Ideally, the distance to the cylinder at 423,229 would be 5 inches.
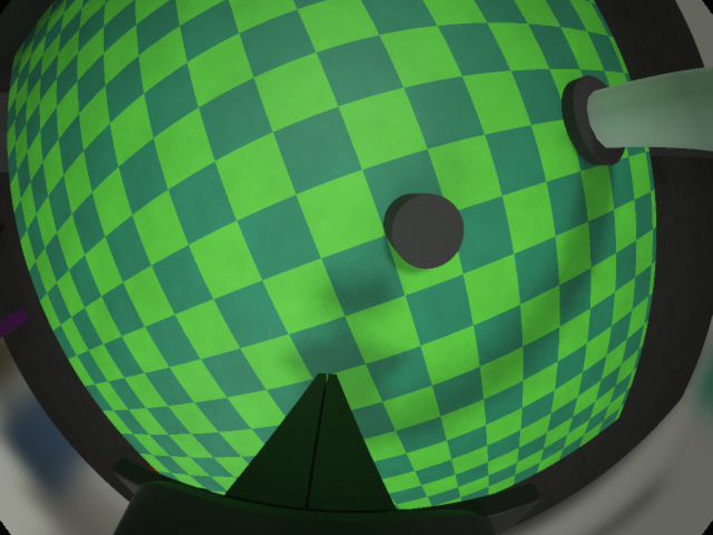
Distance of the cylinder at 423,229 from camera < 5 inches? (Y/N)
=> N
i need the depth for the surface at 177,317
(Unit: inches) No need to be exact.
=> 8
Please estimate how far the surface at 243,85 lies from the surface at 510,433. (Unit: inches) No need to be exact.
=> 19
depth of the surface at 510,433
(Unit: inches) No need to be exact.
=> 11
